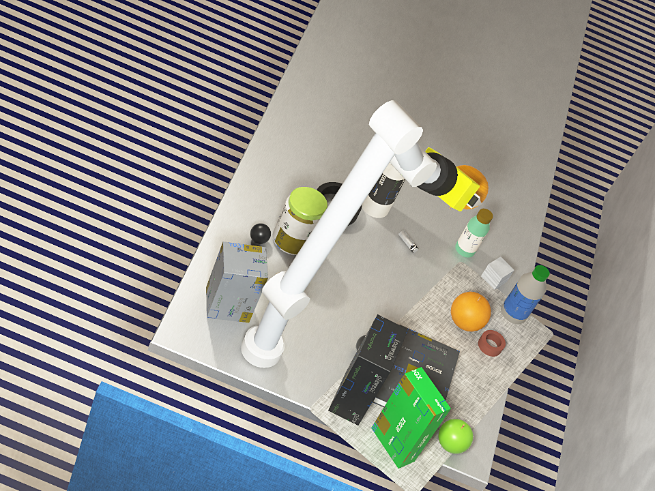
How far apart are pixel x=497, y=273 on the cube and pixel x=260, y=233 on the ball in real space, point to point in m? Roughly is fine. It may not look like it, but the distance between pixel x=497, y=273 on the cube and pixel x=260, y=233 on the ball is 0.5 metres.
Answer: I get 0.5 metres.
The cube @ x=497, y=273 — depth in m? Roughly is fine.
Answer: That's 2.5 metres.
